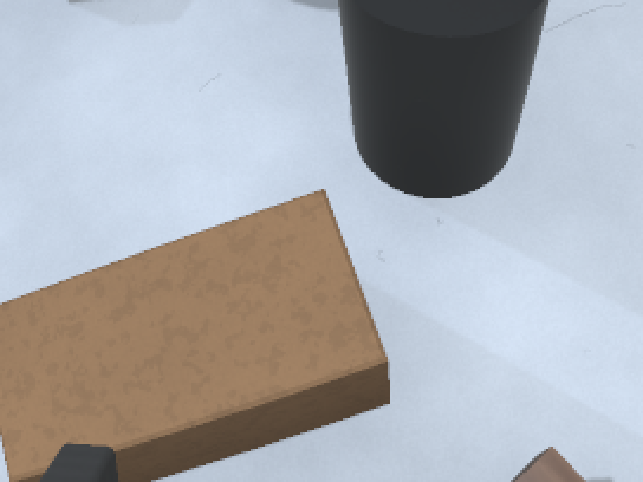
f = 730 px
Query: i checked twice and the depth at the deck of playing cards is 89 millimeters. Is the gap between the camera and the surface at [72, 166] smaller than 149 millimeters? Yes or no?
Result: no
